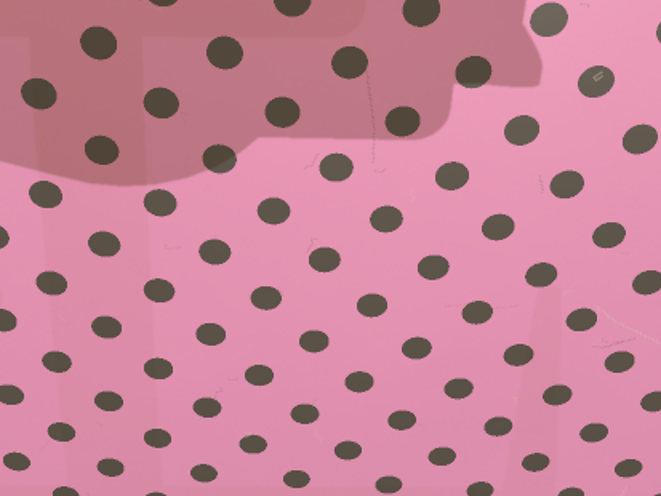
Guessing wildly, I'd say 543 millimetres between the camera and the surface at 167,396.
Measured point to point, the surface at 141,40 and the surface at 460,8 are 64 millimetres apart.
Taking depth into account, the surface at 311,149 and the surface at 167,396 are 83 millimetres apart.
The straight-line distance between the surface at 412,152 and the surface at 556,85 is 33 millimetres.
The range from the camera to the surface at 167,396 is 267 millimetres.
